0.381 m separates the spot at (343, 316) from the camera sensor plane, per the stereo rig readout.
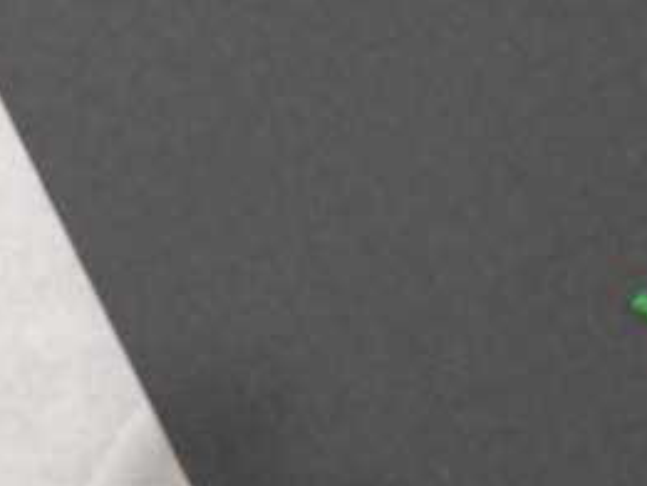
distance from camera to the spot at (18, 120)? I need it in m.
around 0.37 m

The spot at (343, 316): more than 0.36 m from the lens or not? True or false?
true

